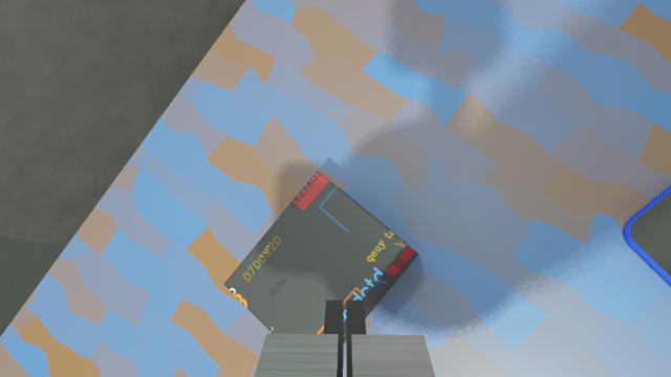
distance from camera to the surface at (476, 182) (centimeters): 30
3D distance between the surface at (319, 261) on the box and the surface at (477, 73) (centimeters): 15
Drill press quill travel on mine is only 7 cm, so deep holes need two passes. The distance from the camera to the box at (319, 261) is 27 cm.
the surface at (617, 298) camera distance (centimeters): 27
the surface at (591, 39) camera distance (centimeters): 31
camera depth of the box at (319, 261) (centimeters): 27
